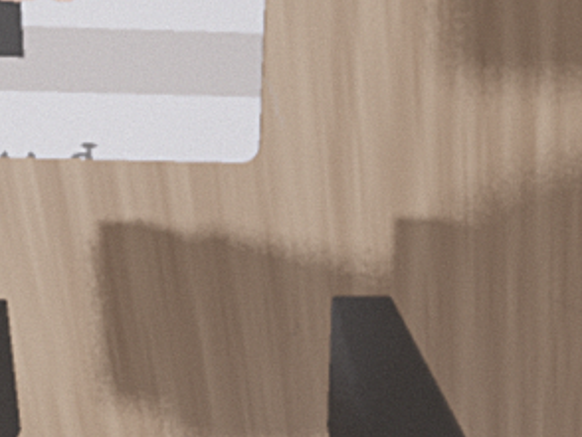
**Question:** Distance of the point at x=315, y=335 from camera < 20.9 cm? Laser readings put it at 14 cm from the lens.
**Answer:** Yes.

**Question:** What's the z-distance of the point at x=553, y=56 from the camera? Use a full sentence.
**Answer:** The distance from the camera to the point at x=553, y=56 is 12.2 cm.

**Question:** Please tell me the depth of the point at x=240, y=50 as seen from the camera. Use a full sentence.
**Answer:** The camera sees the point at x=240, y=50 at a depth of 11.6 cm.

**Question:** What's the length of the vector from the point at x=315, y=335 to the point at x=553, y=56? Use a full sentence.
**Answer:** Going straight from the point at x=315, y=335 to the point at x=553, y=56 covers 7 cm.

